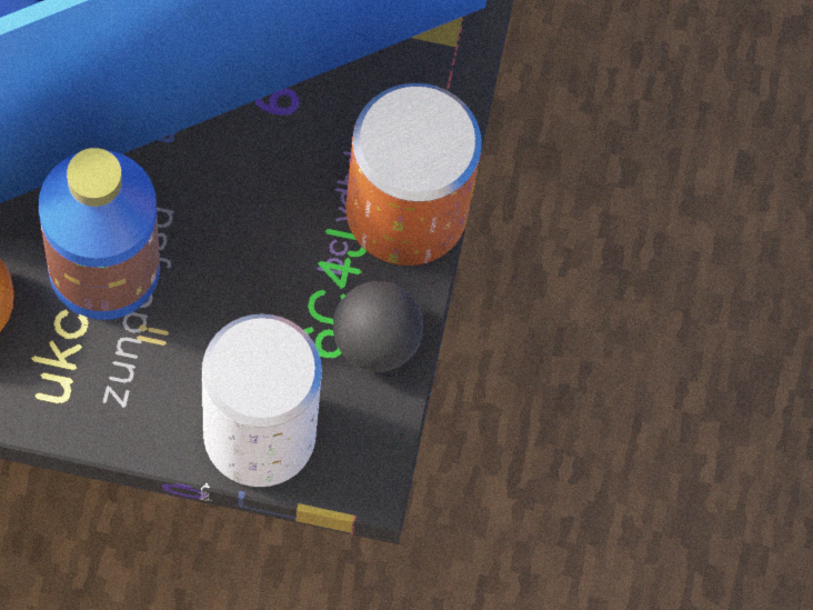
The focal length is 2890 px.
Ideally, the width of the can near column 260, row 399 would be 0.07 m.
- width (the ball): 0.05 m
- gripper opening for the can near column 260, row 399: 0.06 m
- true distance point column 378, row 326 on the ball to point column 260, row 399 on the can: 0.12 m
